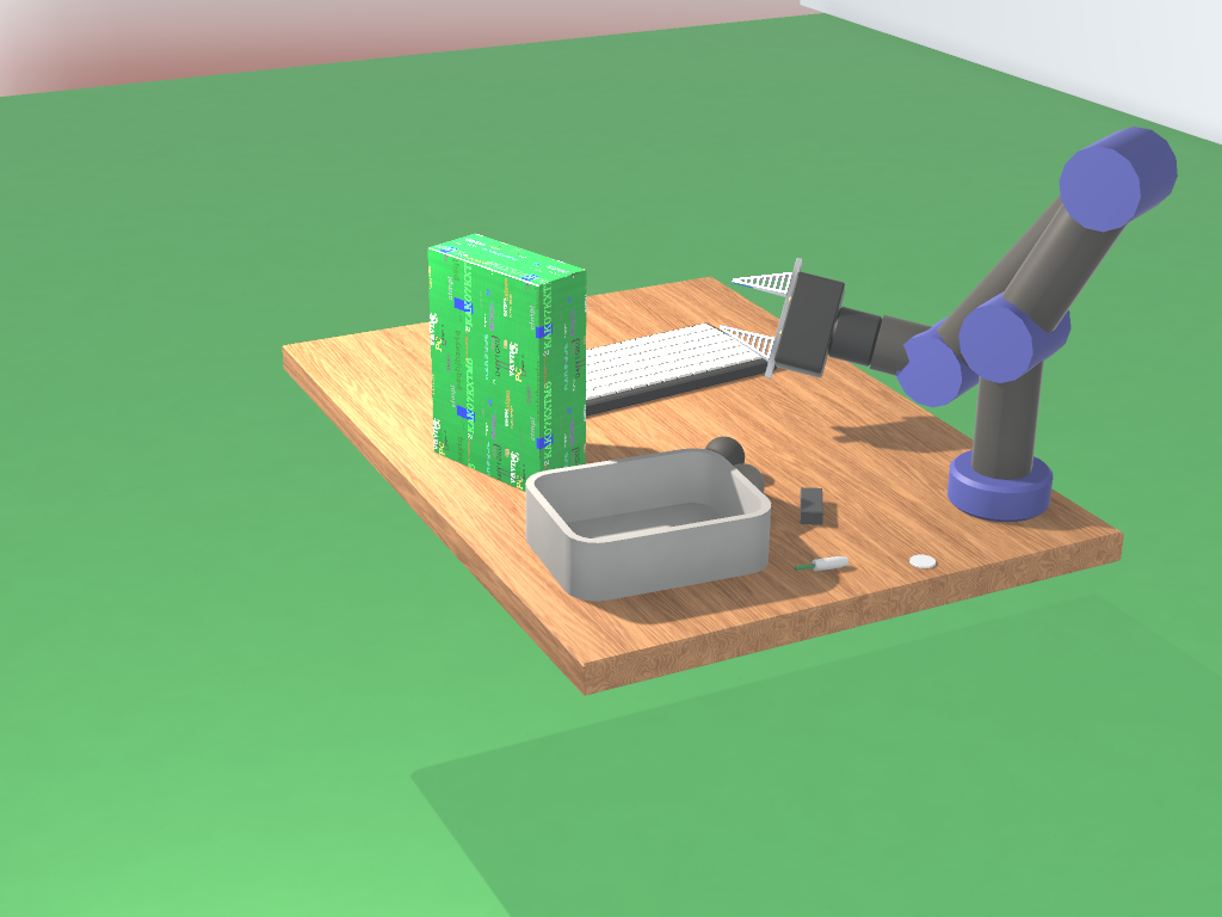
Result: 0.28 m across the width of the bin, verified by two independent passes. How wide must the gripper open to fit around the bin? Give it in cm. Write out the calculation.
Actual size: about 28.0 cm (as stated)
There's nothing to calculate: the width is 28.0 cm.
